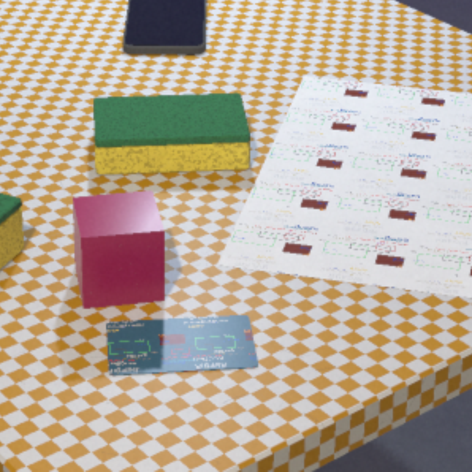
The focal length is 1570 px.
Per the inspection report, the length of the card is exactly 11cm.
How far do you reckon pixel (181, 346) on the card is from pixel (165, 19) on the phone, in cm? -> ~62cm
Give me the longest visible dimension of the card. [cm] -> 11cm
